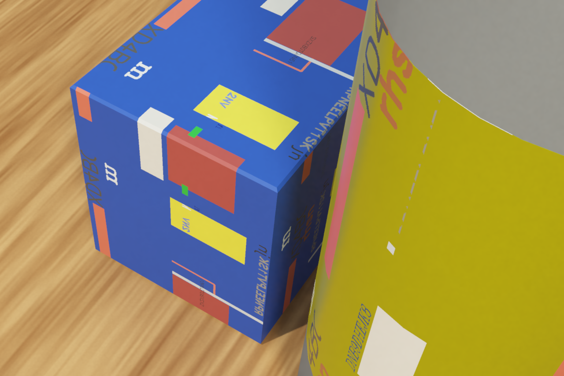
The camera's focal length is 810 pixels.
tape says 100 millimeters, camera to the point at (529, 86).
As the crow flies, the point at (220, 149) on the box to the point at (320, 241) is 66 millimeters.
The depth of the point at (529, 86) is 100 millimeters.
